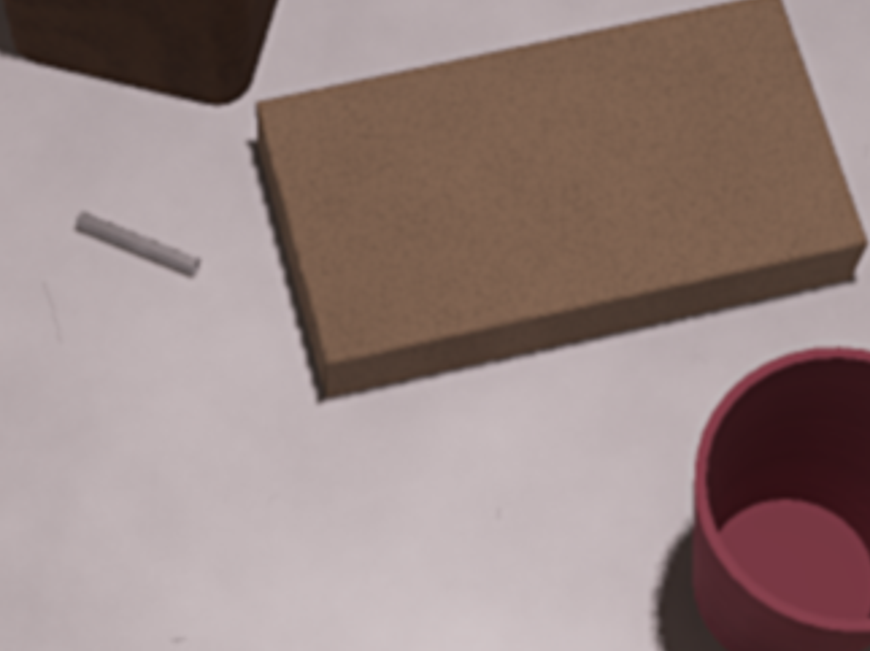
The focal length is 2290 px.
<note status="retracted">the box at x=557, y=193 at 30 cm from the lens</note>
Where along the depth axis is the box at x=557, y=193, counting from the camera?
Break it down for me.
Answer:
Real size ≈ 9.1 cm
Edges: (529, 45), (595, 335)
Size in pixels = √((595 − 529)² + (335 − 45)²) = 297 px
Distance = focal length × real size / size in pixels = 2290 × 9.1 / 297 = 70.2 cm
